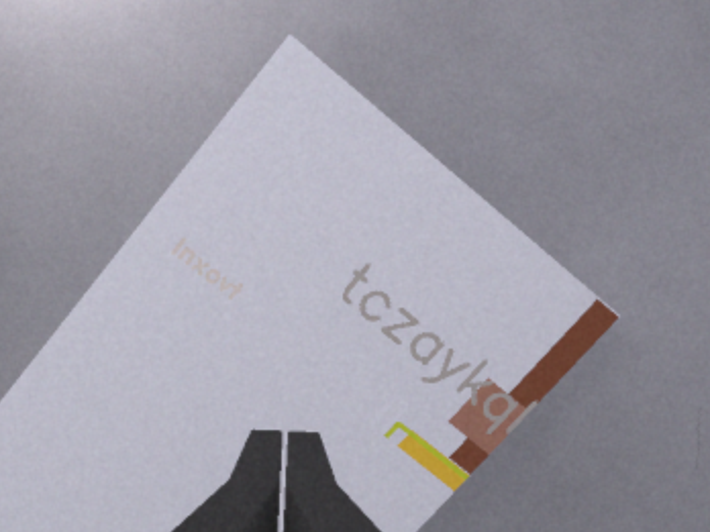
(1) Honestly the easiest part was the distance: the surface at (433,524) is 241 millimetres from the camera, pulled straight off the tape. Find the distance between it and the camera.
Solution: 241 millimetres from the camera.
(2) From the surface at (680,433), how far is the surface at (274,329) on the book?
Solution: 143 millimetres
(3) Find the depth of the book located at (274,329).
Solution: It's 210 millimetres away.
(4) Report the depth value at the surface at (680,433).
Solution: 238 millimetres from the camera.
